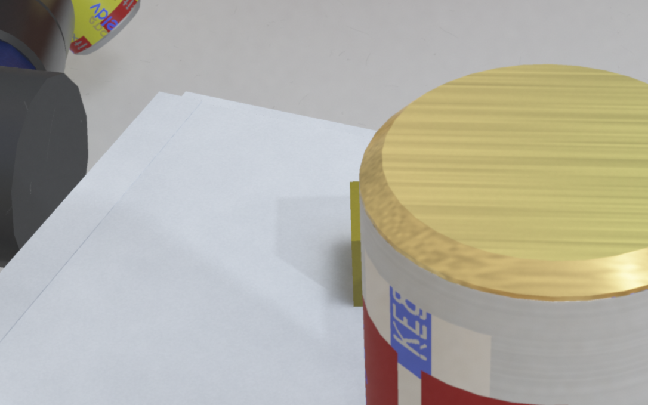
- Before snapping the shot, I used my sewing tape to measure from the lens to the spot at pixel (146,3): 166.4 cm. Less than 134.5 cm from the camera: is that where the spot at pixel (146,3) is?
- no
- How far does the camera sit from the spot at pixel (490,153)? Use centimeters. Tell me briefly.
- 42.2 cm.
